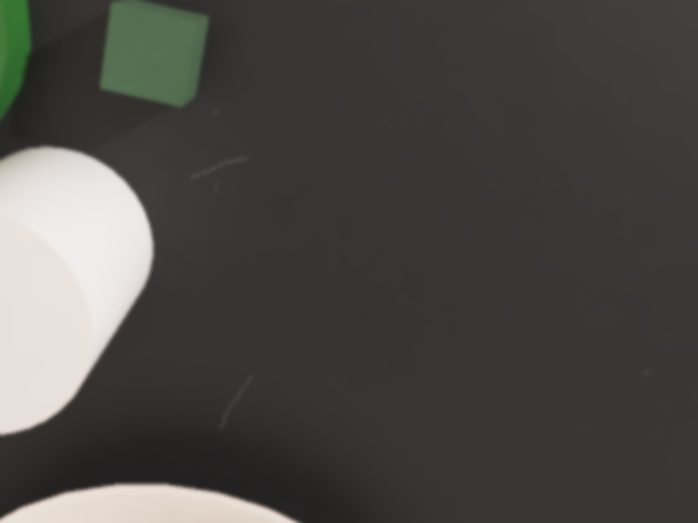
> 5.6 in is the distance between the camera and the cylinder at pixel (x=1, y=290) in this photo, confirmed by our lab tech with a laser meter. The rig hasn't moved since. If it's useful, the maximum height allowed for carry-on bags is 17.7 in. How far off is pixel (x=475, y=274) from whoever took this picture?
Depth: 7.4 in.
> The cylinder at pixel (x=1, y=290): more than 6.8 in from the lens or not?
no
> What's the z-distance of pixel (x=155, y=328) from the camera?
The depth is 7.6 in.
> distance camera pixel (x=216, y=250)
It's 7.4 in away.
